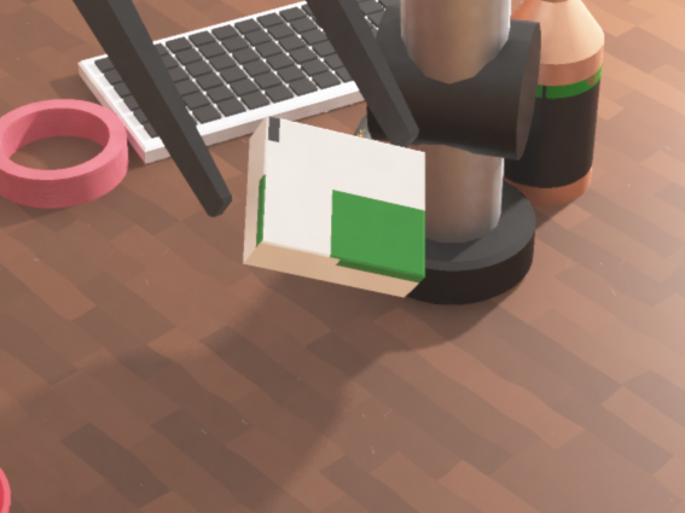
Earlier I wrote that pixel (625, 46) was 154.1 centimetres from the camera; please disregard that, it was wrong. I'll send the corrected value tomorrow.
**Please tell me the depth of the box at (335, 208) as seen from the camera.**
The depth is 80.3 centimetres.

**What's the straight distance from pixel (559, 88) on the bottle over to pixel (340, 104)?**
Estimated: 20.6 centimetres.

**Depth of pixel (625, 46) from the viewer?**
The depth is 143.9 centimetres.

